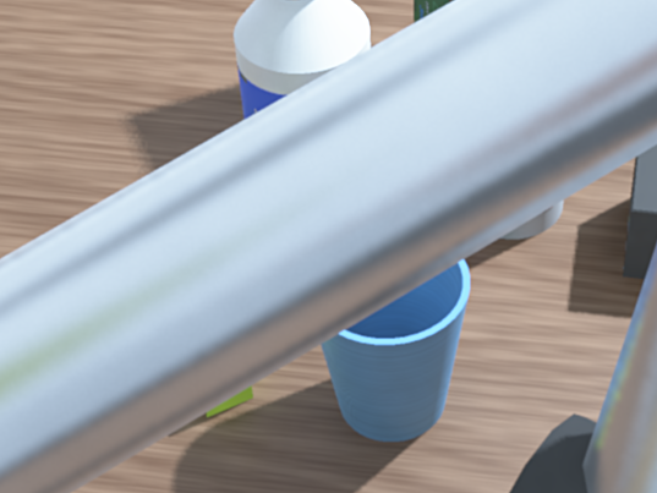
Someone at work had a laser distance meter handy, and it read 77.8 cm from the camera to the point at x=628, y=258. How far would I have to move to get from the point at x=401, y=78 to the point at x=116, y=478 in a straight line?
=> It comes to 38.2 cm.
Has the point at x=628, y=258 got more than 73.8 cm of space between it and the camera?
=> Yes.
